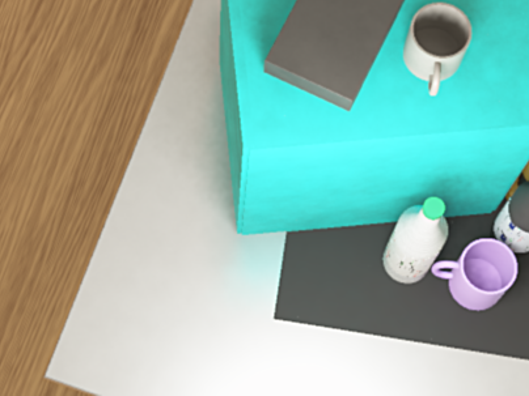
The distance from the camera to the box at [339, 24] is 197 cm.
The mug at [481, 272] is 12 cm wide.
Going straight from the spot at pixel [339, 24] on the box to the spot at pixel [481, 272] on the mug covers 61 cm.
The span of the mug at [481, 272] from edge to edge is 12 cm.
